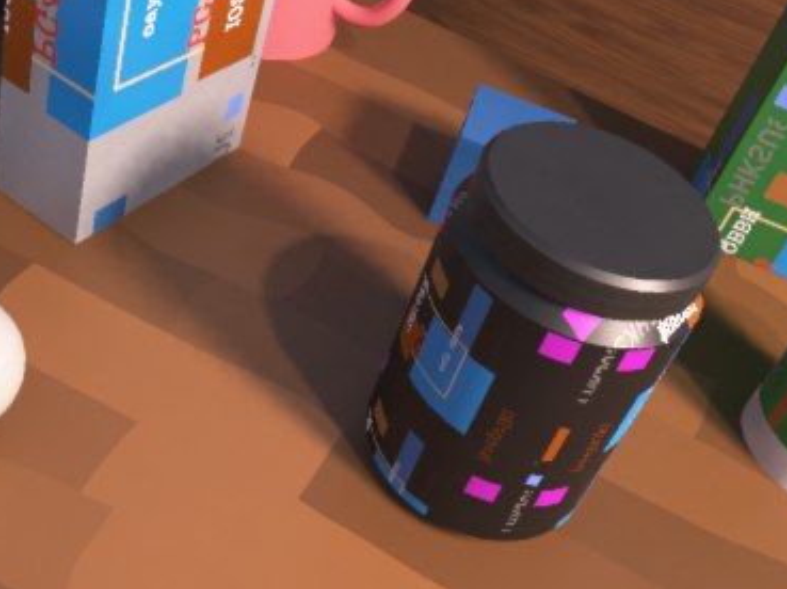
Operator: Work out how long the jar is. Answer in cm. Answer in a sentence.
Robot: That's around 13 cm.
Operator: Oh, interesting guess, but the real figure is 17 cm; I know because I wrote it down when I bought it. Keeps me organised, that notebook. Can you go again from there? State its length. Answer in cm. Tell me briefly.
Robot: 17 cm end to end.
